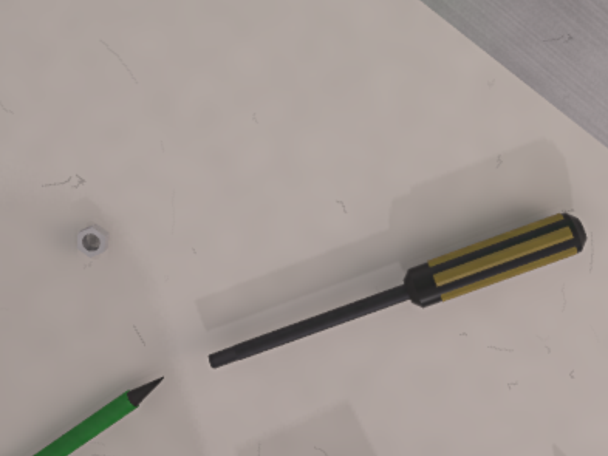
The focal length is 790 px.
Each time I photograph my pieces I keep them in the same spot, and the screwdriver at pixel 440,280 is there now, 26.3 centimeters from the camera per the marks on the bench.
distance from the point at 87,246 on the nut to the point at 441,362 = 13.2 centimeters
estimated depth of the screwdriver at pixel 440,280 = 26.3 centimeters
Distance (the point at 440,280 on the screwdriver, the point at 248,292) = 6.8 centimeters
